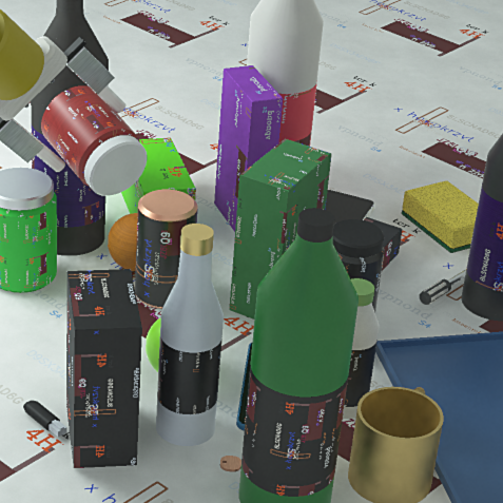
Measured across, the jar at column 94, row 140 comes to 0.07 m.
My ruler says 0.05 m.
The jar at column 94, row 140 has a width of 0.05 m.
